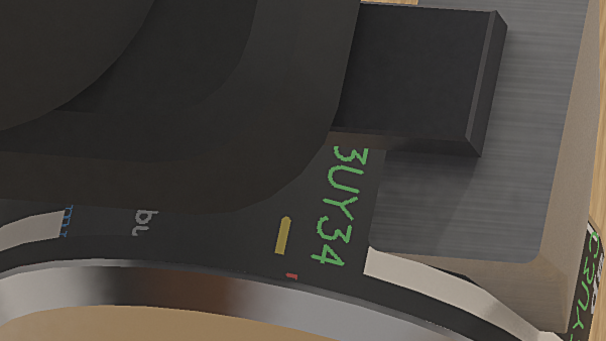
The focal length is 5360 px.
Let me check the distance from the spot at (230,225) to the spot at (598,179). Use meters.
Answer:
1.36
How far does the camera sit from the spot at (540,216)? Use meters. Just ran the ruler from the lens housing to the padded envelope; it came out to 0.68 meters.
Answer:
0.65
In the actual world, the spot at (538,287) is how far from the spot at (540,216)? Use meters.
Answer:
0.04
